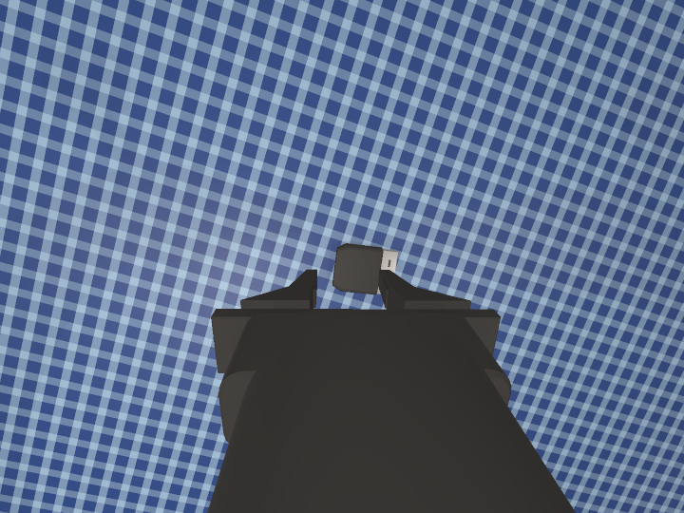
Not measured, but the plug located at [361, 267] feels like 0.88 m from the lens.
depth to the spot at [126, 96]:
0.23 m.
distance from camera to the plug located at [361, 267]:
0.25 m.
